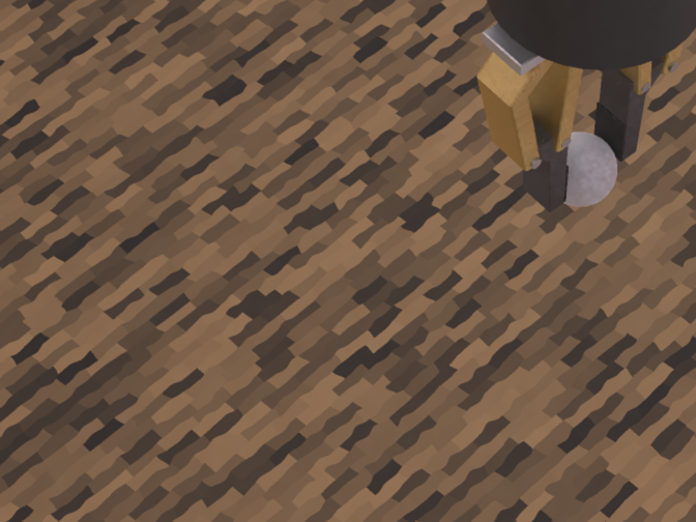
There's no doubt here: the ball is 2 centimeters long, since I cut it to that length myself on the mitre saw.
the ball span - 2 centimeters
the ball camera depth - 74 centimeters
